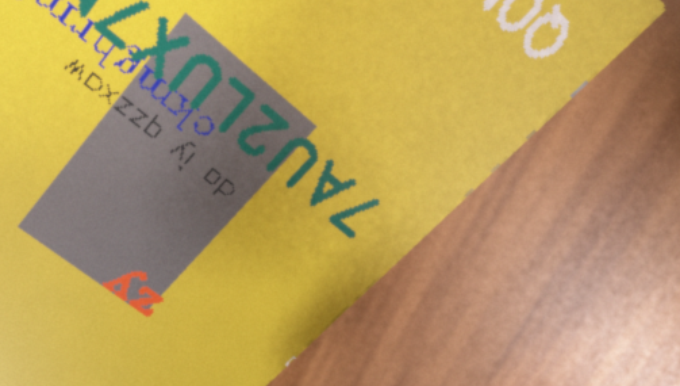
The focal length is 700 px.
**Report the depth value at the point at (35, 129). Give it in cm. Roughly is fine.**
~10 centimeters

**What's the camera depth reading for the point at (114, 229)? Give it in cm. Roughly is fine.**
~10 centimeters

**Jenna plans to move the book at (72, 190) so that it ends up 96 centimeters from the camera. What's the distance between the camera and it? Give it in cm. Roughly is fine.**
~10 centimeters

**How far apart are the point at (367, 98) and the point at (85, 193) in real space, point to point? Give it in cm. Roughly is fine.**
~4 centimeters

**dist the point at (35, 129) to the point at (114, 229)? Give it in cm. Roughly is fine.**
~2 centimeters

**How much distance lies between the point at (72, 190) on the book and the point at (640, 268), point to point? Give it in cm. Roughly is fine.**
~10 centimeters

